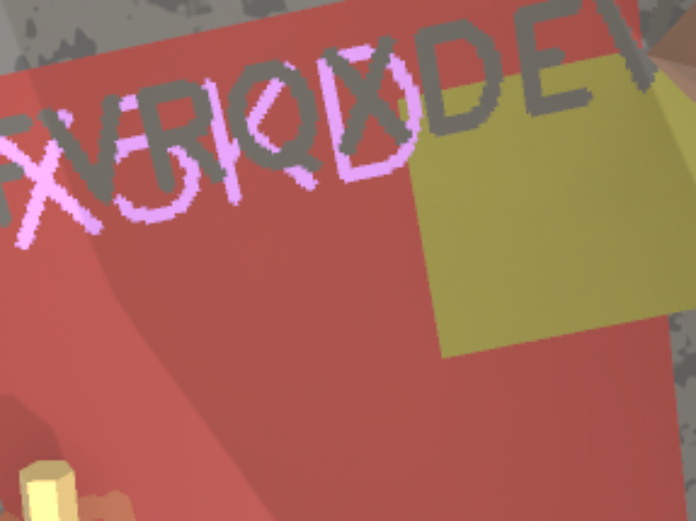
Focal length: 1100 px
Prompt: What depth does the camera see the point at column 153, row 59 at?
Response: 0.095 m

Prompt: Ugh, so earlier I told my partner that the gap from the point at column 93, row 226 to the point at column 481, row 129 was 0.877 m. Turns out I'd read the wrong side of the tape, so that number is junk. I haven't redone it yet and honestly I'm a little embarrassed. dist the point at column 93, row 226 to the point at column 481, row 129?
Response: 0.035 m

